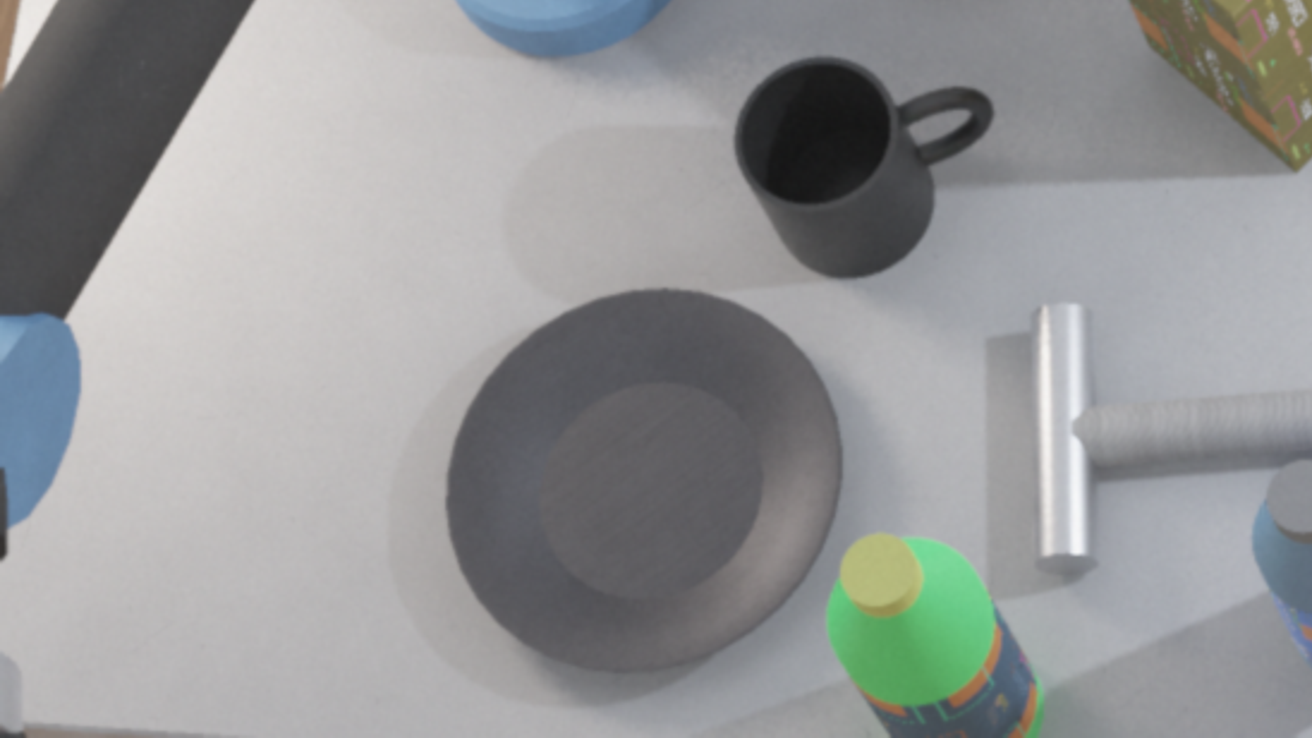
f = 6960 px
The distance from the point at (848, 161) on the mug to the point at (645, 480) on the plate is 0.5 ft.
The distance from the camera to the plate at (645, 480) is 9.6 ft.
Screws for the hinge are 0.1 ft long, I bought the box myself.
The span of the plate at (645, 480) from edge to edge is 0.6 ft.
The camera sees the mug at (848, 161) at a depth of 9.7 ft.
